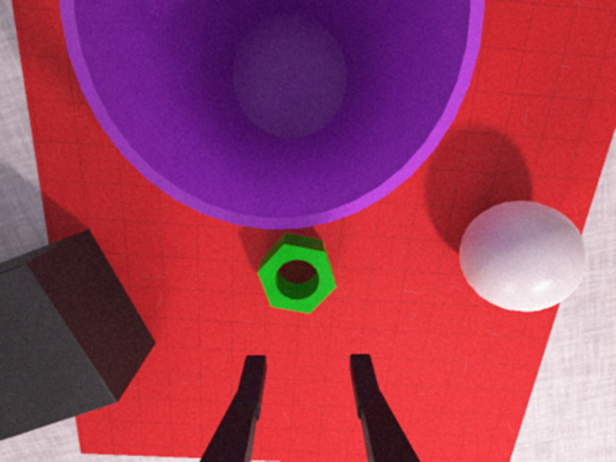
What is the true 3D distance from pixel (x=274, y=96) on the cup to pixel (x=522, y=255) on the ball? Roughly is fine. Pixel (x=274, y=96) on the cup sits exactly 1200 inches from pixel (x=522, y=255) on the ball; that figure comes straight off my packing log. It looks closer to 6 inches, so I'd double-check that 1200 inches.
